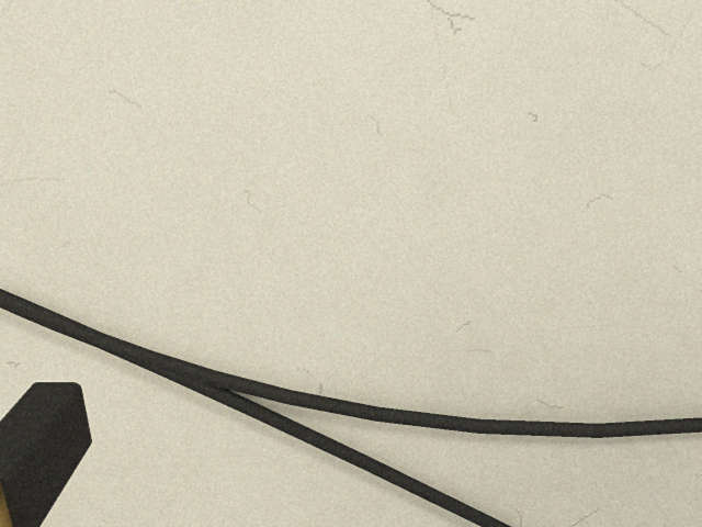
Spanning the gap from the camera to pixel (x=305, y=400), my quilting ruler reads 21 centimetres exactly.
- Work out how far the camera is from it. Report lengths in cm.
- 21 centimetres
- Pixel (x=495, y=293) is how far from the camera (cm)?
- 20 centimetres
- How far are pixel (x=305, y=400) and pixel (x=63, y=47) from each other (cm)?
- 13 centimetres
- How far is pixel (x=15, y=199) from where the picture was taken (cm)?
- 19 centimetres
